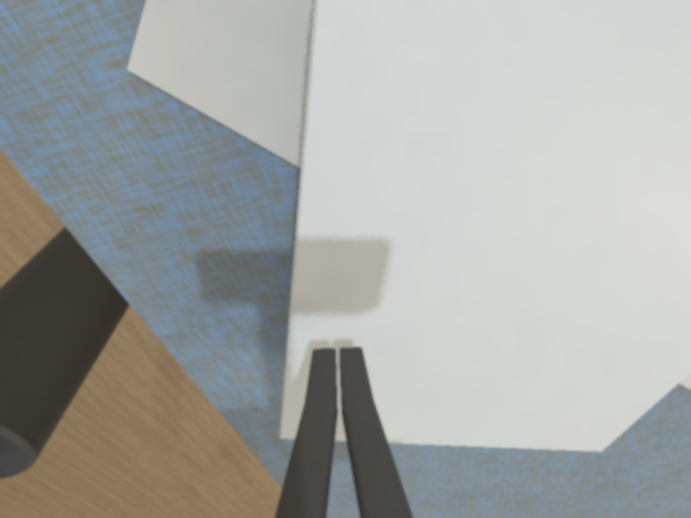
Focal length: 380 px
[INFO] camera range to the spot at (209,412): 1.474 m
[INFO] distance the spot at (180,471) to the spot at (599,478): 1.916 m
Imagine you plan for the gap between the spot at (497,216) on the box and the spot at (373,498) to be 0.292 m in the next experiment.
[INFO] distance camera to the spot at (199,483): 1.849 m
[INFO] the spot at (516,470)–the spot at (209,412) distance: 1.396 m
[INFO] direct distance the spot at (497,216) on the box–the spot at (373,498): 0.083 m
